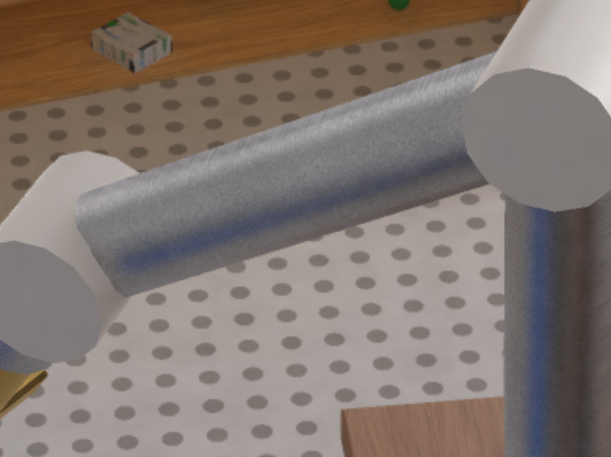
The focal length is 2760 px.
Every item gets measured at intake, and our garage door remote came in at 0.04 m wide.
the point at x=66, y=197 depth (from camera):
1.31 m.
